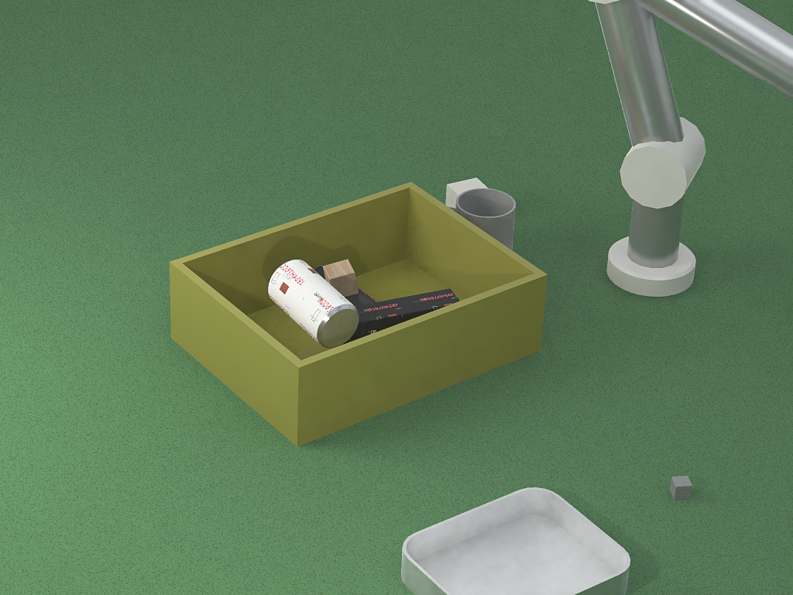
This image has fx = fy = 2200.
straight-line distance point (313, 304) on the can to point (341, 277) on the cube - 15 centimeters
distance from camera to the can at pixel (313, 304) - 281 centimeters
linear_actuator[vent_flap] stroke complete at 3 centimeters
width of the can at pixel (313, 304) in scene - 6 centimeters
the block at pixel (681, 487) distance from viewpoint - 270 centimeters
